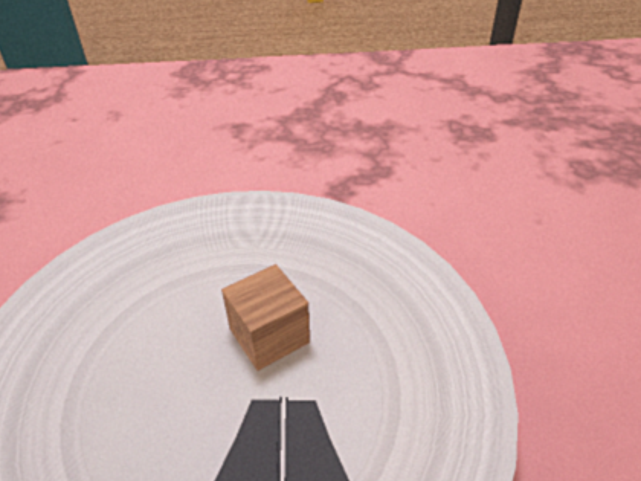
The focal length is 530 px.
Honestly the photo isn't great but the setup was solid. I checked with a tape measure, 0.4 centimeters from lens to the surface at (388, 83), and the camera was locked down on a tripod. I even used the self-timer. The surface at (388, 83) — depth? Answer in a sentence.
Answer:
About 44.4 centimeters, going by the photo. Is 0.4 centimeters a typo?
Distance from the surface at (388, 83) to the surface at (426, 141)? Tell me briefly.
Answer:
Roughly 9.4 centimeters in a straight line.
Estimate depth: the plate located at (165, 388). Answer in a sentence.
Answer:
I'd estimate 22.6 centimeters.
